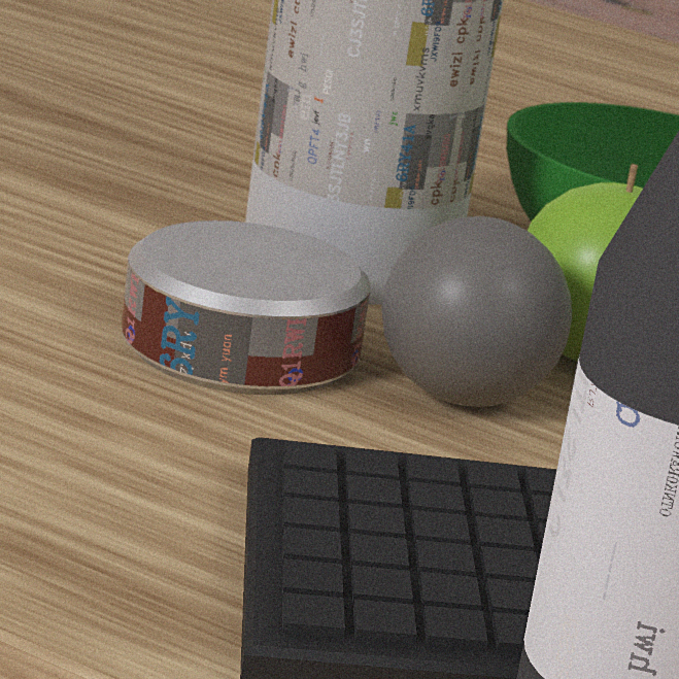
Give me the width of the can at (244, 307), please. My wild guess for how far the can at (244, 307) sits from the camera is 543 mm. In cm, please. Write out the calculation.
Distance ≈ 71.1 cm
Endpoints: (124, 292), (363, 323)
Size in pixels = √((363 − 124)² + (323 − 292)²) = 241 px
Focal length ≈ 2050 px
Actual size = distance × size in pixels ÷ focal length = 71.1 × 241 ÷ 2050 = 8.4 cm
